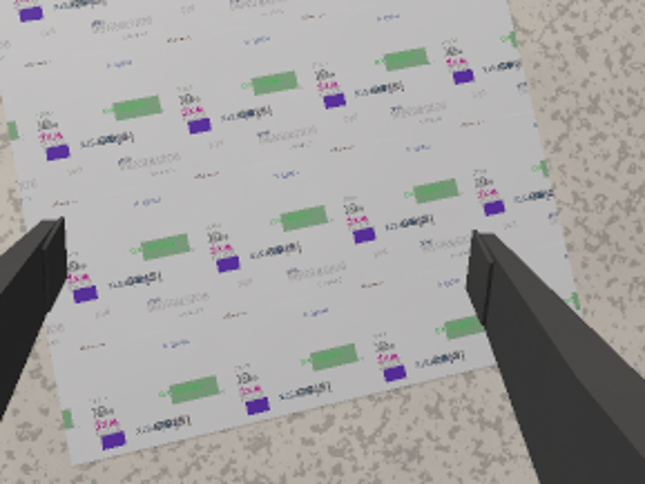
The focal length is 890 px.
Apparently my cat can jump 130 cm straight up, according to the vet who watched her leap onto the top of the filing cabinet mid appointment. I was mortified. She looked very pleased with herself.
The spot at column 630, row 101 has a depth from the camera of 38 cm.
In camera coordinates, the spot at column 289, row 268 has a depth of 35 cm.
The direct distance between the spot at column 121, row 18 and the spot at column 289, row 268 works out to 12 cm.
